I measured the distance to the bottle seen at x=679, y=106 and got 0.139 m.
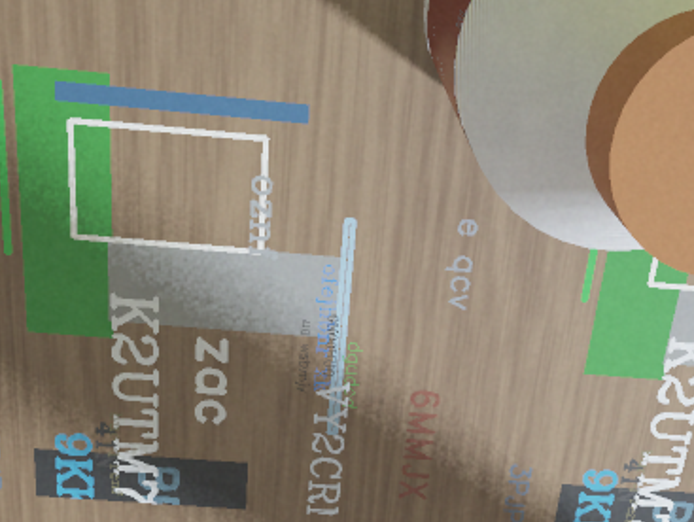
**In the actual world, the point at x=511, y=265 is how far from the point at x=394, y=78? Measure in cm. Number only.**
8

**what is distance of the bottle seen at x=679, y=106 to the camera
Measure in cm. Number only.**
13.9

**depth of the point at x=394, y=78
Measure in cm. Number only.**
33

